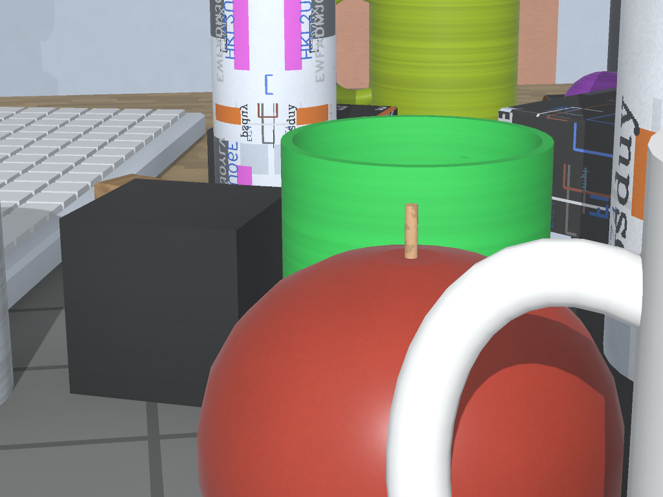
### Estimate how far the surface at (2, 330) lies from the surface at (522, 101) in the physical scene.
0.573 metres.

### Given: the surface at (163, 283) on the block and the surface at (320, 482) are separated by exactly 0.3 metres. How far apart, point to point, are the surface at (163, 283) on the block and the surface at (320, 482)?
0.3 metres.

